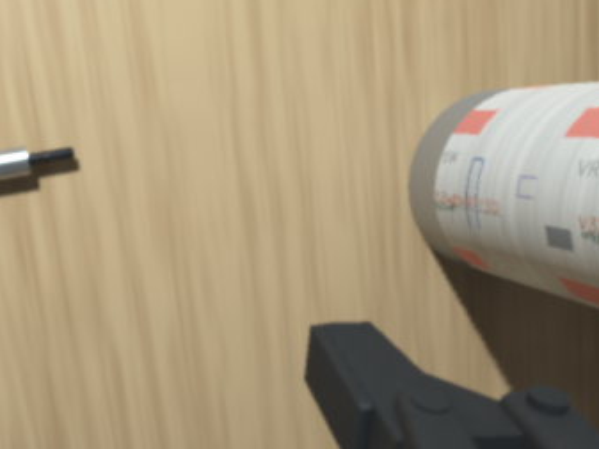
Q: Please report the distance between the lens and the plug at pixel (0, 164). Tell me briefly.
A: Measured from the camera, the plug at pixel (0, 164) is 7 inches away.
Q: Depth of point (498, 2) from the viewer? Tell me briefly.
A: Point (498, 2) sits 9.6 inches from the camera.
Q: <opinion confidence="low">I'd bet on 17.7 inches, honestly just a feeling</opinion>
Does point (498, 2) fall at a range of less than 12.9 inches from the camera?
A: Yes
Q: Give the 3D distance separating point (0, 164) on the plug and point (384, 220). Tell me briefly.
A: A straight line from point (0, 164) on the plug to point (384, 220) would be 5.1 inches long.
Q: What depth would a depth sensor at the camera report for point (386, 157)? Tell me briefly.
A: The distance between the lens and point (386, 157) is 9.4 inches.
